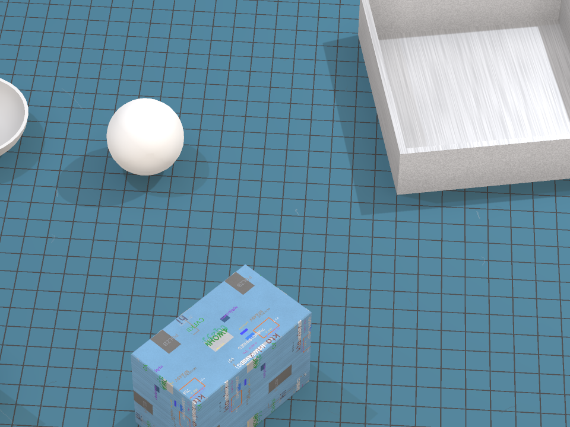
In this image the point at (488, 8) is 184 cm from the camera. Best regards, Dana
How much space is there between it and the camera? 184 cm
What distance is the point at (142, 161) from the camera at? 168 cm
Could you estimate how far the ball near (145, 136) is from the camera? 168 cm
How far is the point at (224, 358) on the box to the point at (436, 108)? 41 cm
